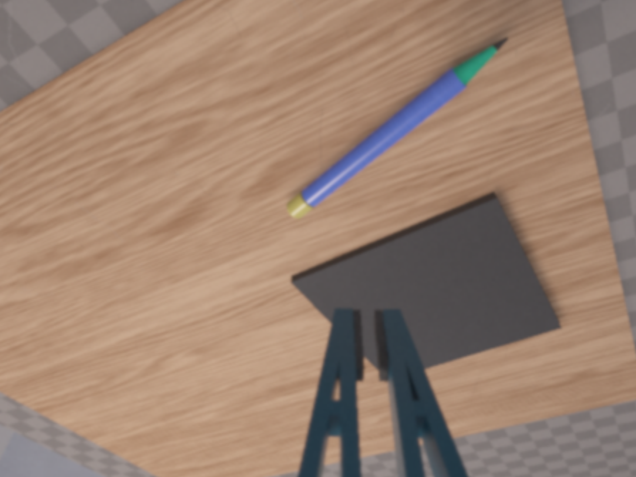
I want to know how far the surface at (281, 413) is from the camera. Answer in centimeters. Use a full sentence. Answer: In camera coordinates, the surface at (281, 413) has a depth of 32.5 centimetres.
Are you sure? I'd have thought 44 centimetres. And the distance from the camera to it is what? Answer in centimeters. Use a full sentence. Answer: Seen from the camera, the surface at (281, 413) lies at a depth of 32.5 centimetres.
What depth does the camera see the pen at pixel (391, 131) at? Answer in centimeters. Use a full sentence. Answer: Seen from the camera, the pen at pixel (391, 131) lies at a depth of 16.8 centimetres.
